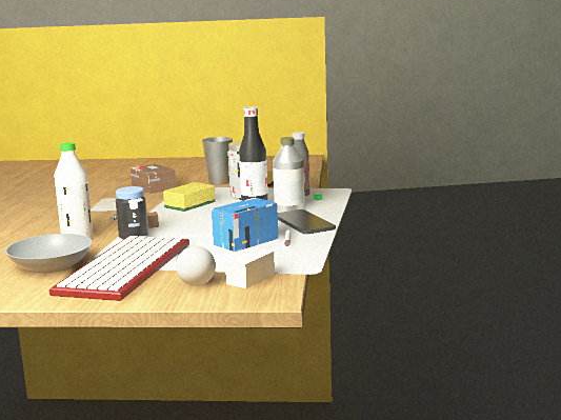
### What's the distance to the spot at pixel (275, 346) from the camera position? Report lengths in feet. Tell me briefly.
Somewhere near 8.4 feet.

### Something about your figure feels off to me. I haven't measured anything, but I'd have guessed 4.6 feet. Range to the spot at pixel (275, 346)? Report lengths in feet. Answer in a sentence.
The spot at pixel (275, 346) sits about 8.4 feet away.

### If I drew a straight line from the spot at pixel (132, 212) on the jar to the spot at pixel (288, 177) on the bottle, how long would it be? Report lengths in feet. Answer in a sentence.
My estimate is 1.2 feet.

